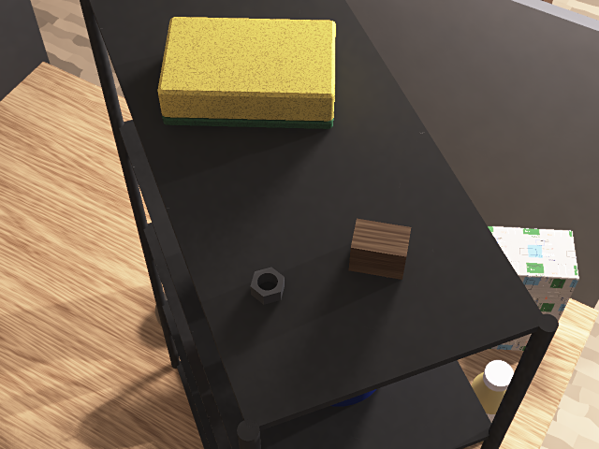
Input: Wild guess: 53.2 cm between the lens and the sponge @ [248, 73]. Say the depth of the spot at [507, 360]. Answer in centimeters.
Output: 107.9 cm
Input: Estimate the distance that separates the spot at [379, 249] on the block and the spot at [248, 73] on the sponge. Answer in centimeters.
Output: 14 cm
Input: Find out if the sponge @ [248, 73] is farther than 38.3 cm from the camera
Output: yes
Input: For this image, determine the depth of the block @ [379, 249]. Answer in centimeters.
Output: 45 cm
